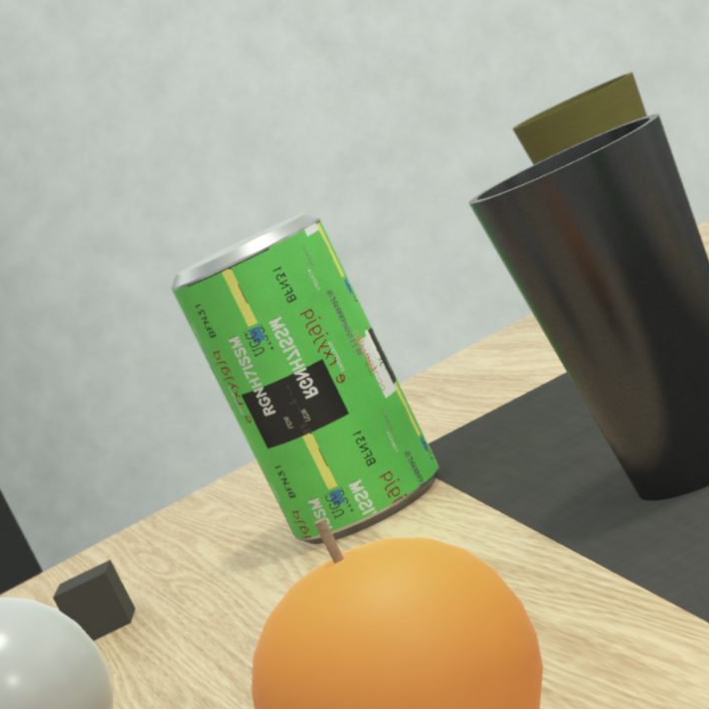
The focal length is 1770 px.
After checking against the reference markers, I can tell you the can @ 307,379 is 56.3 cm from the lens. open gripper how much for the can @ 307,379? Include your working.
Depth = 56.3 cm (from the question)
Edges: (235, 418), (380, 346)
Apparent size = √((380 - 235)² + (418 - 346)²) = 162 px
True size = depth × apparent size / focal length = 56.3 × 162 / 1770 = 5.2 cm
